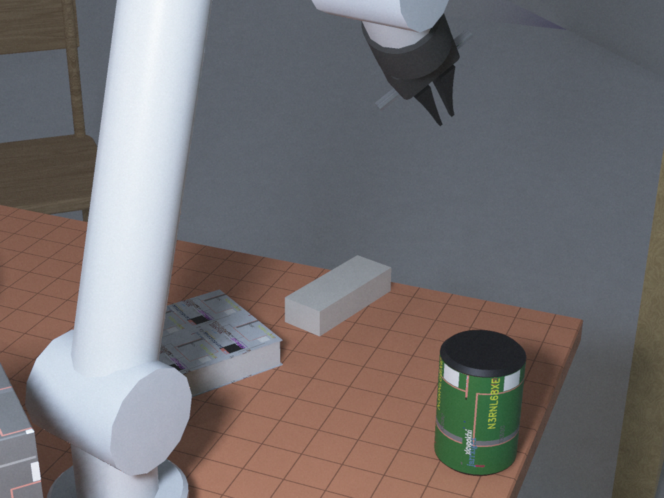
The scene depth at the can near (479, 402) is 0.956 m.
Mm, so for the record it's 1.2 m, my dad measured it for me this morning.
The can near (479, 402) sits 1.2 m from the camera.
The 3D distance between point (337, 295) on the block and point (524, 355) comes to 0.377 m.
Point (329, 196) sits 4.655 m from the camera.
